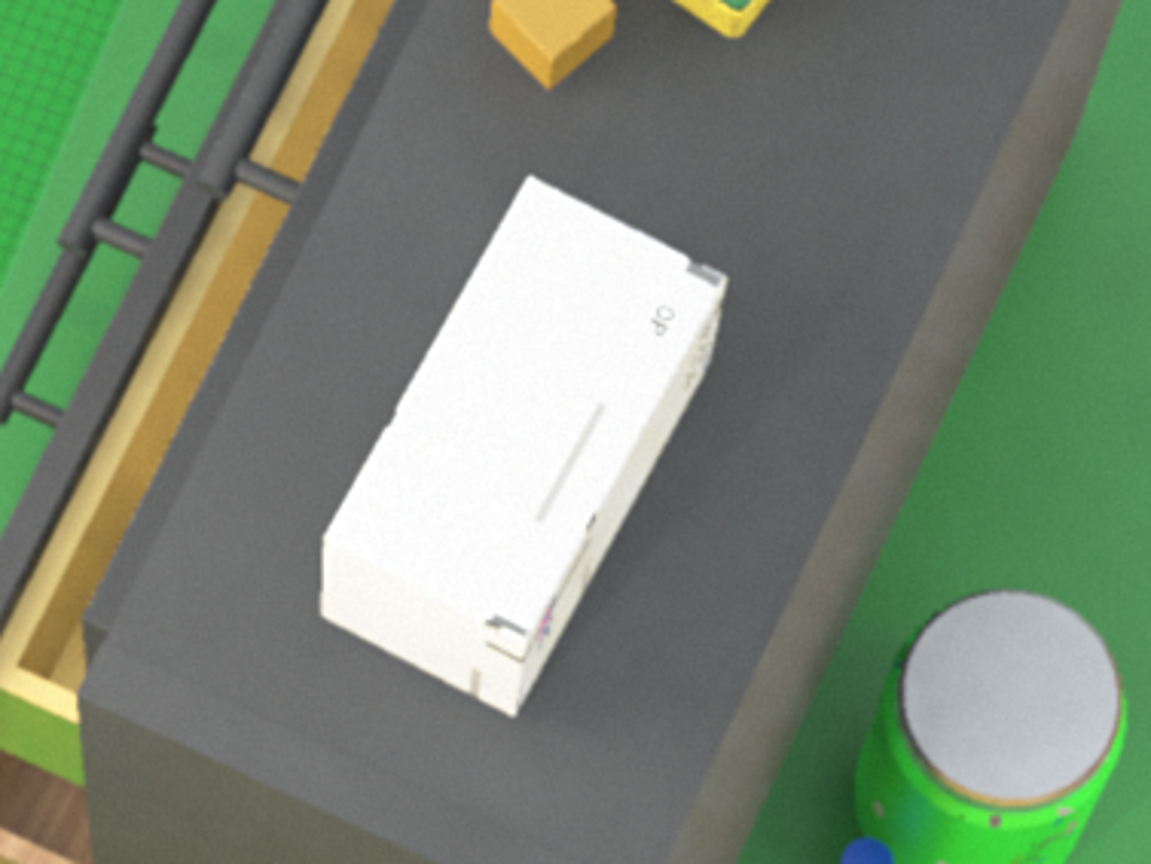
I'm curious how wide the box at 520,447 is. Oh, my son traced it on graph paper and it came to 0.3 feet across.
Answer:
0.3 feet.
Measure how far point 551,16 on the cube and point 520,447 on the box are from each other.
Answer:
Approx. 0.7 feet.
